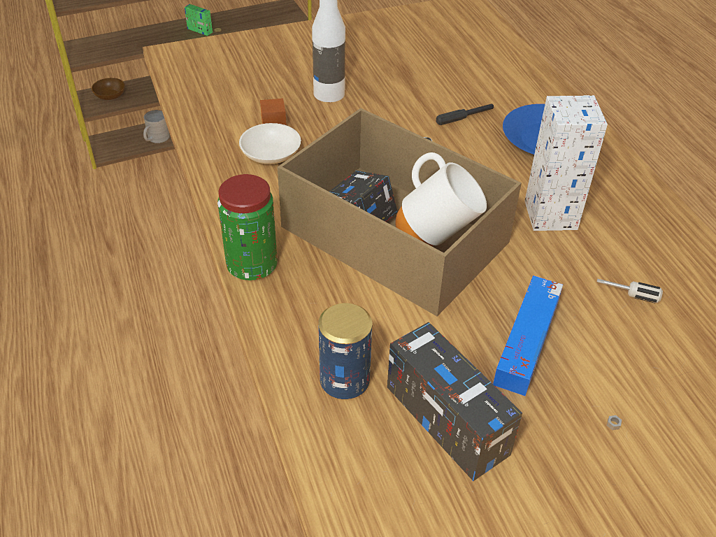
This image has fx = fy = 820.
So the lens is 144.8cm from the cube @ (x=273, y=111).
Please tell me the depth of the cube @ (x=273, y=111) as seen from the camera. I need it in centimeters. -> 144.8cm
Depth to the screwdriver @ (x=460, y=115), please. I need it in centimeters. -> about 149.8cm
